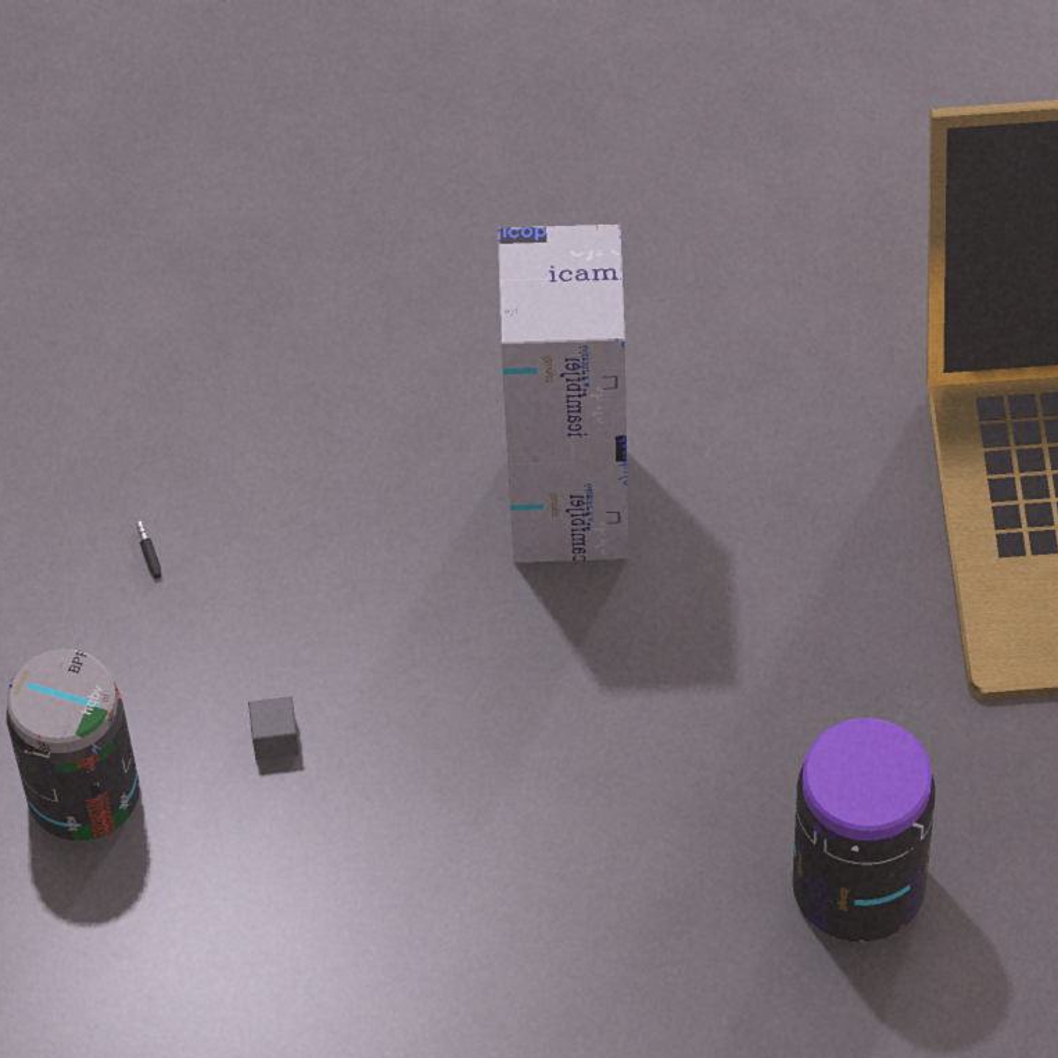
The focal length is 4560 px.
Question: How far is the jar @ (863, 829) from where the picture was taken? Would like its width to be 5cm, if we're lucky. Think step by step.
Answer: True span ≈ 7.3 cm
Endpoints: (794, 826), (930, 833)
Apparent span = √((930 − 794)² + (833 − 826)²) = 136 px
Depth = focal length × true span / apparent span = 4560 × 7.3 / 136 = 244.8 cm
